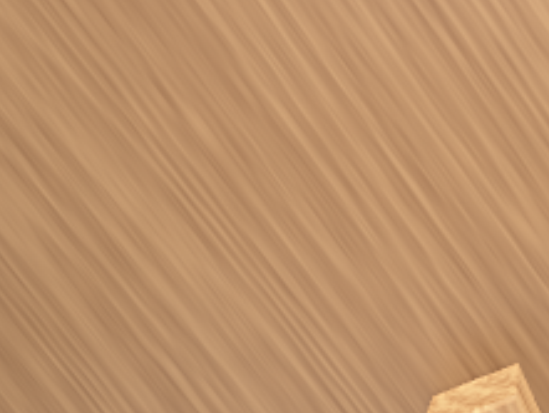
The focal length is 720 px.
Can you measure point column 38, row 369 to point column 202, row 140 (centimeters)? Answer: In the real scene, point column 38, row 369 and point column 202, row 140 are separated by 10.2 centimetres, point to point.
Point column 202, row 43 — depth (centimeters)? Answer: Measured from the camera, point column 202, row 43 is 23.6 centimetres away.
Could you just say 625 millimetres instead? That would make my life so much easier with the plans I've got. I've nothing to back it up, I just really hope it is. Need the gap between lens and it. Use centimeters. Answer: Relative to the camera, point column 202, row 43 sits at a depth of 23.6 centimetres.
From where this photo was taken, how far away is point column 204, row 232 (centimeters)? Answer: The camera sees point column 204, row 232 at a depth of 24.3 centimetres.
